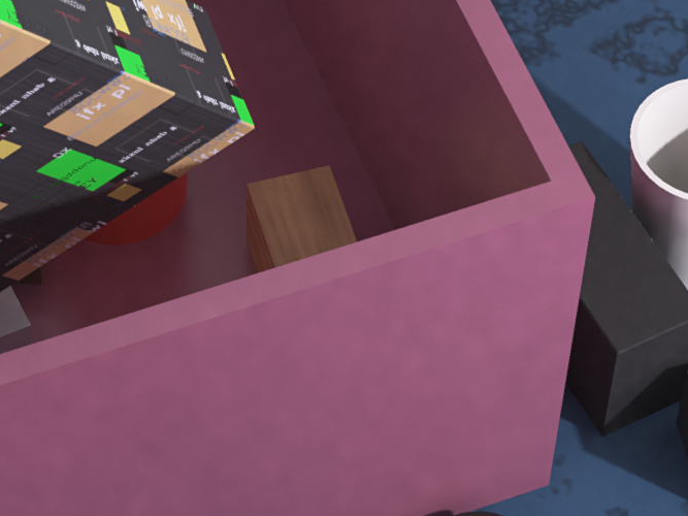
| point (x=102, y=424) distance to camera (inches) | 47.1 |
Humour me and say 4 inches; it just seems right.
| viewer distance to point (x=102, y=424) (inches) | 47.1 |
